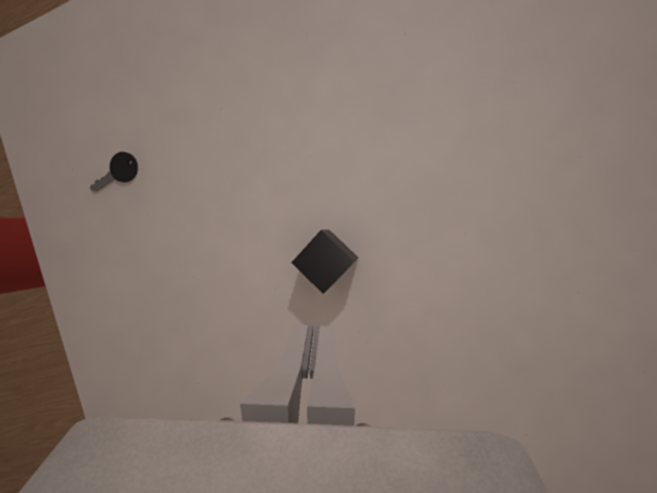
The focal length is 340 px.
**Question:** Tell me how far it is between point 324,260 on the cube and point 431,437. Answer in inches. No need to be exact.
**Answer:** 7 inches

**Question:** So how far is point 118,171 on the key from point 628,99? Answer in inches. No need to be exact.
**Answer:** 16 inches

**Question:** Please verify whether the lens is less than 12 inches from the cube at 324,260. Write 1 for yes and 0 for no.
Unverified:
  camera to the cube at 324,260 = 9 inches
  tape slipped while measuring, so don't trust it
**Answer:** 1

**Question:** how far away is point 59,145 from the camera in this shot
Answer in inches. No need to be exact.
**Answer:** 13 inches

